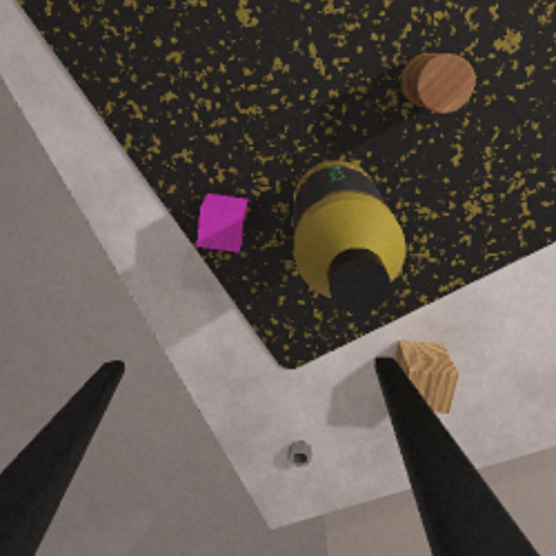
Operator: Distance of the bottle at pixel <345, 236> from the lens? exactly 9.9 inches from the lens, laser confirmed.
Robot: Seen from the camera, the bottle at pixel <345, 236> lies at a depth of 9.9 inches.
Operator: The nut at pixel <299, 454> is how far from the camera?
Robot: The camera depth at the nut at pixel <299, 454> is 19.6 inches.
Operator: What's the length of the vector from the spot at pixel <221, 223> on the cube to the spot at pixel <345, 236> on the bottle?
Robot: In the real scene, the spot at pixel <221, 223> on the cube and the spot at pixel <345, 236> on the bottle are separated by 4.7 inches, point to point.
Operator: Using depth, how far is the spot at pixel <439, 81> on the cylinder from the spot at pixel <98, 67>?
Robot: The segment joining the spot at pixel <439, 81> on the cylinder and the spot at pixel <98, 67> has a length of 9.6 inches.
